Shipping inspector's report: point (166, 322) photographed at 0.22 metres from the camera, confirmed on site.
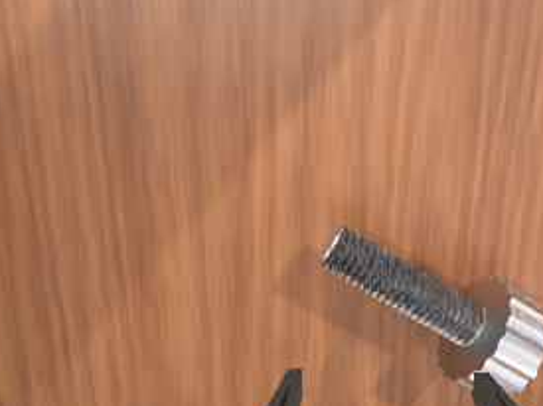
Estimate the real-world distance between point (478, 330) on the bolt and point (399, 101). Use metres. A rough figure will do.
0.1 metres.

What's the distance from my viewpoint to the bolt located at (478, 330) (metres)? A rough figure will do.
0.16 metres.

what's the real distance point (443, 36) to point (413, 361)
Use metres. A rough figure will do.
0.15 metres.

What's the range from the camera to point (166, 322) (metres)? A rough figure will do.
0.22 metres.

